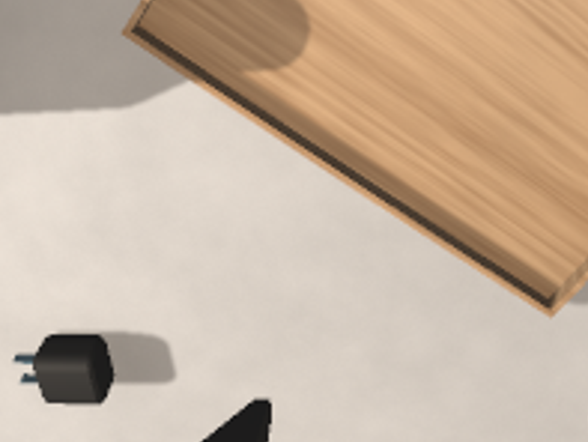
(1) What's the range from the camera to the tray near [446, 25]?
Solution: 0.369 m
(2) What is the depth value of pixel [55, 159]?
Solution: 0.424 m
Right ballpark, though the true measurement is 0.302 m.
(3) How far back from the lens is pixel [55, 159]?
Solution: 0.302 m
